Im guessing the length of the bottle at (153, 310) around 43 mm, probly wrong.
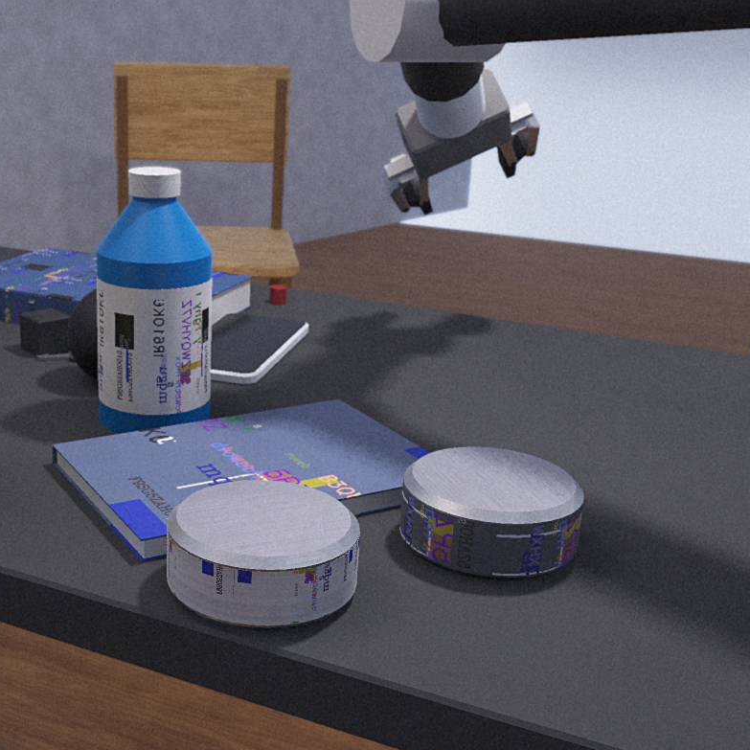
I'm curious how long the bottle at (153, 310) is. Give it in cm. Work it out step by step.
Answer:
Depth ≈ 66.2 cm
Endpoints: (154, 168), (154, 427)
Apparent size = 427 − 168 = 259 px
Focal length ≈ 1140 px
Real size = depth × apparent size / focal length = 66.2 × 259 / 1140 = 15.0 cm
